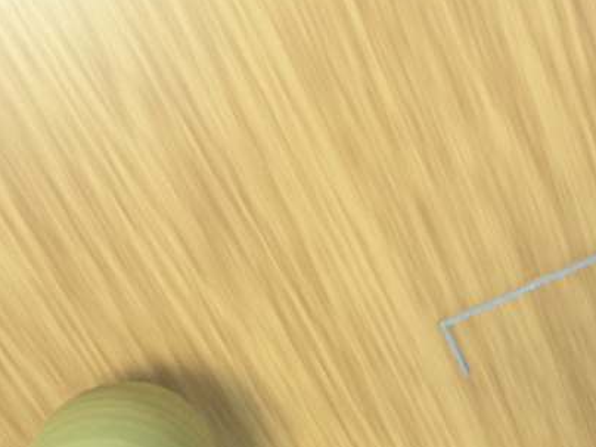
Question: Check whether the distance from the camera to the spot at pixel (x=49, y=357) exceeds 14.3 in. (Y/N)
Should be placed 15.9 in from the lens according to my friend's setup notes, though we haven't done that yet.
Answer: N.

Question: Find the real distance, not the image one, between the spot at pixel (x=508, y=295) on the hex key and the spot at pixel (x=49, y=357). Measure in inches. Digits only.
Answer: 6.9

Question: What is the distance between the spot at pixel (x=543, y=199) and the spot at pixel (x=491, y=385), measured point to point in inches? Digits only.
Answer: 3

